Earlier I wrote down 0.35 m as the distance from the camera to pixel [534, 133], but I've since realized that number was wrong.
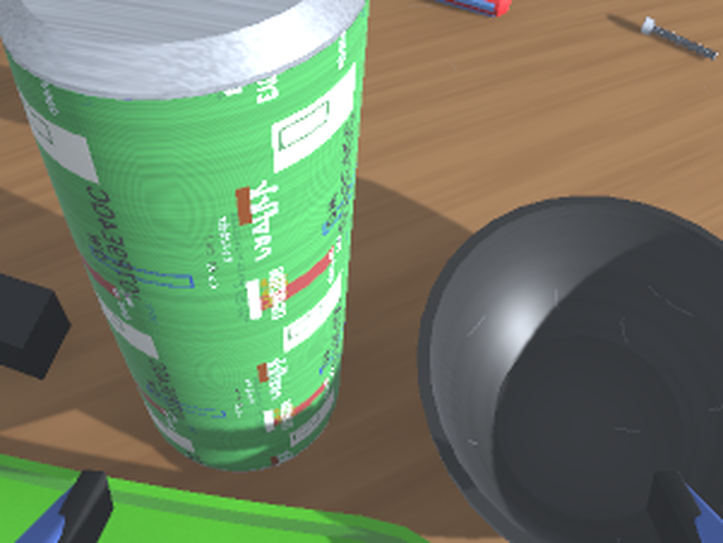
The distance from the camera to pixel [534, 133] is 0.265 m.
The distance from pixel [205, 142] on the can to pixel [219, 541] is 0.12 m.
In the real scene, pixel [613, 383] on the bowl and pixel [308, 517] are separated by 0.096 m, point to point.
